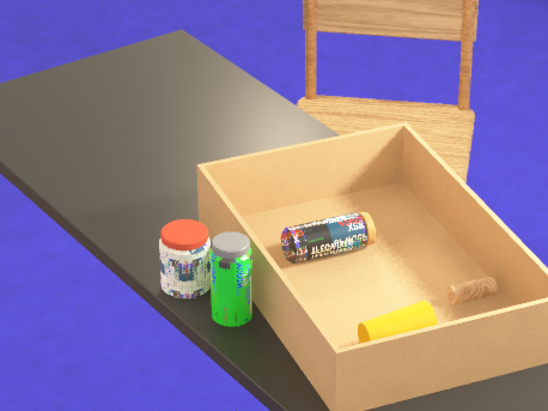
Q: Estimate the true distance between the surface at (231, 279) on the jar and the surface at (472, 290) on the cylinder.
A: 0.4 meters.
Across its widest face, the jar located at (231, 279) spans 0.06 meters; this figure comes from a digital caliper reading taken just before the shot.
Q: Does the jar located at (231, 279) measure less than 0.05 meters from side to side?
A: No.
